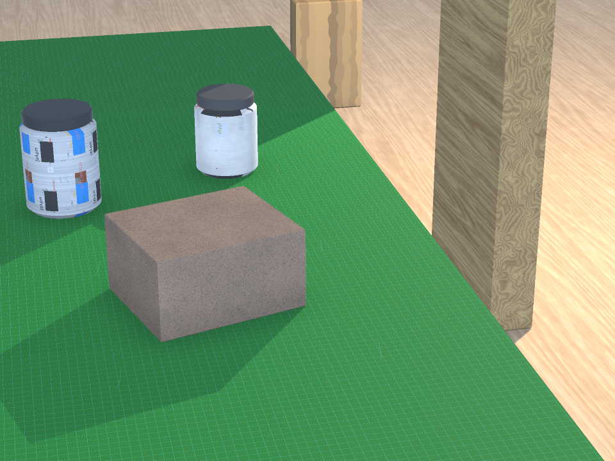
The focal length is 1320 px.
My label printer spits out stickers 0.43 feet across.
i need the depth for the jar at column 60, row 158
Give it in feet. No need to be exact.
approximately 5 feet

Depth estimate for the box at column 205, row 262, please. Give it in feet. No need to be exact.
approximately 4 feet

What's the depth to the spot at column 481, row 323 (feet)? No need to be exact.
approximately 4 feet

